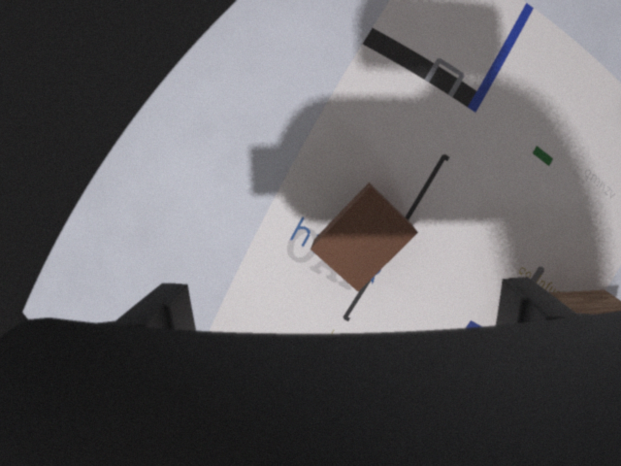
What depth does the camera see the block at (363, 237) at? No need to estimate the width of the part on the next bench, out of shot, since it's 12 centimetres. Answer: Approx. 21.9 centimetres.
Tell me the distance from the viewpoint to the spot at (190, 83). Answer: Approx. 23.1 centimetres.
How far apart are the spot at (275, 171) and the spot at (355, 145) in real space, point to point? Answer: Approx. 5.3 centimetres.
